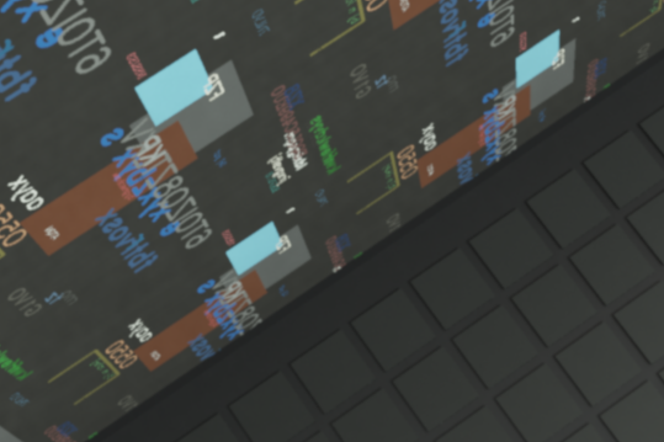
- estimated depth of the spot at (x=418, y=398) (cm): 36.9
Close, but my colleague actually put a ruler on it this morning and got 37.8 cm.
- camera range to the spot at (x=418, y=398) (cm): 37.8
